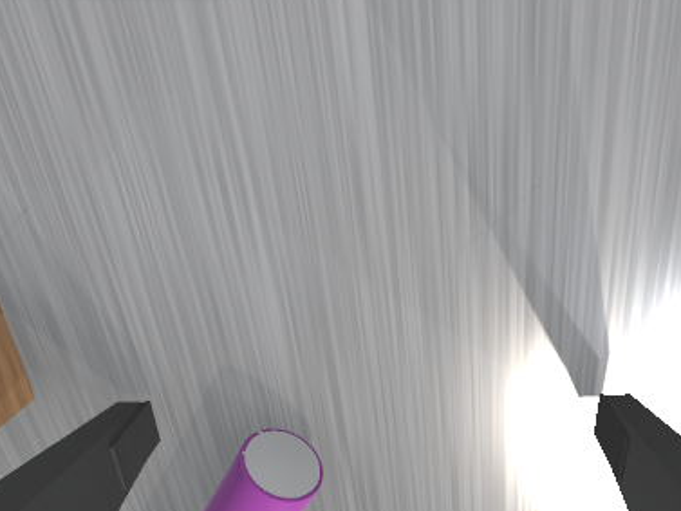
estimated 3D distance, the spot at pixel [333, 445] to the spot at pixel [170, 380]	0.044 m
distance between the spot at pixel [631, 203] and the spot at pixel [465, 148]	0.037 m
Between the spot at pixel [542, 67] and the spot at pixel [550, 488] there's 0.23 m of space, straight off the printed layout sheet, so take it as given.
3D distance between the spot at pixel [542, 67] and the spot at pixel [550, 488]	0.23 m
